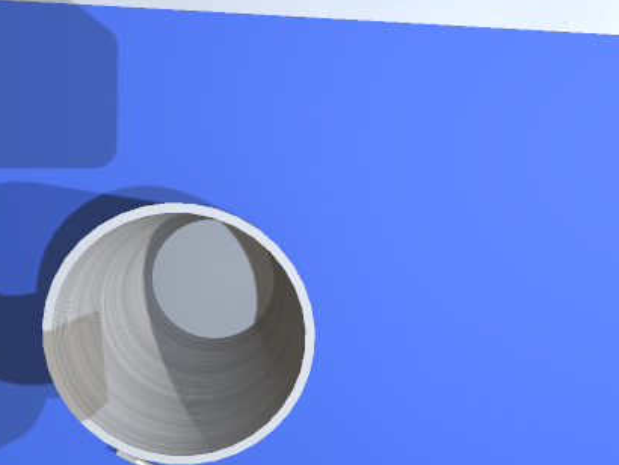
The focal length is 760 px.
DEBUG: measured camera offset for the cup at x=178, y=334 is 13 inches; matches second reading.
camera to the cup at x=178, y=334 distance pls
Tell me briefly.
According to the information above, 13 inches.
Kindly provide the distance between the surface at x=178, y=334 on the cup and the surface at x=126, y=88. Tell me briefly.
4.2 inches
